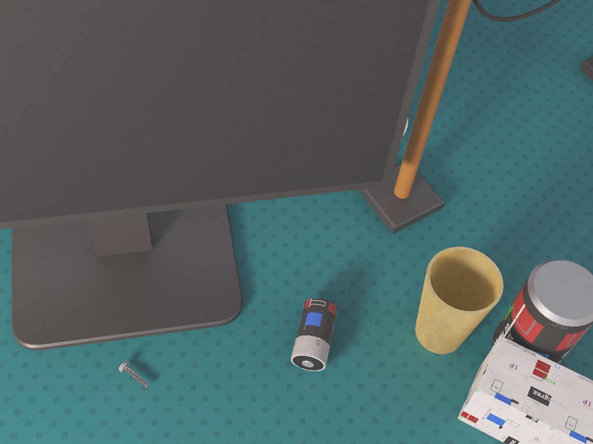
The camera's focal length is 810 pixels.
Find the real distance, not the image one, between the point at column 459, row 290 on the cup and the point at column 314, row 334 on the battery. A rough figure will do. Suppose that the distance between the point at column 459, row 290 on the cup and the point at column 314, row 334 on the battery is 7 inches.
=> 7 inches
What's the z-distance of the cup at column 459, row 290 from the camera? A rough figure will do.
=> About 37 inches
